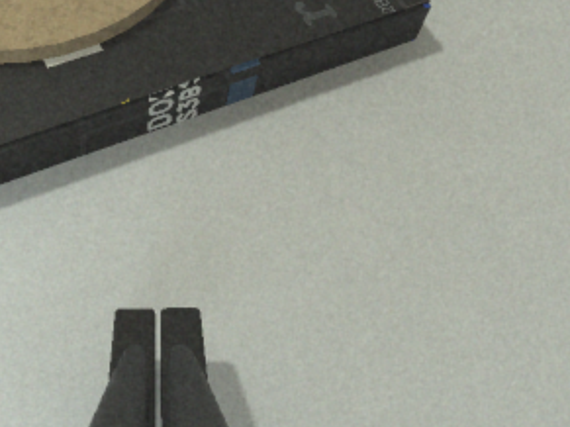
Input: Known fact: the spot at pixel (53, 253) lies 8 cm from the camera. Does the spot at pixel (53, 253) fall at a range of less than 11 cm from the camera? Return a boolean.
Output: True
